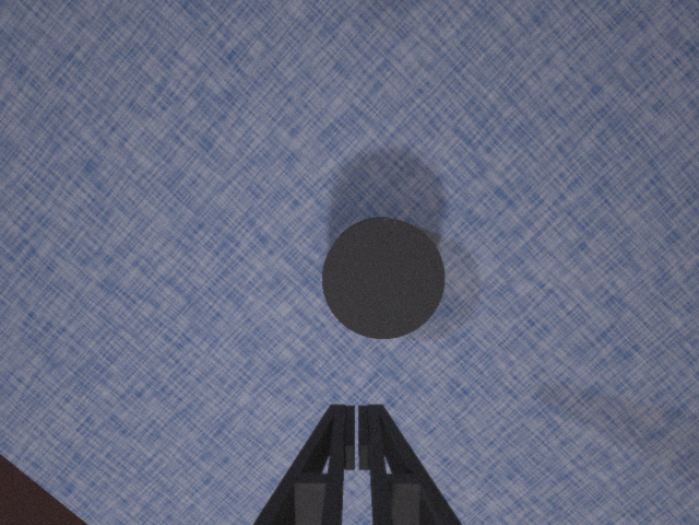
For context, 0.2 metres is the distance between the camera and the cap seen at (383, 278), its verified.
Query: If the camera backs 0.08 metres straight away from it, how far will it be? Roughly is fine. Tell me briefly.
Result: Going by the figure you gave, it's 0.28 metres.
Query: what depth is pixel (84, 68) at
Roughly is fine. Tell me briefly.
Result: Along the camera's viewing axis, pixel (84, 68) is 0.21 metres out.
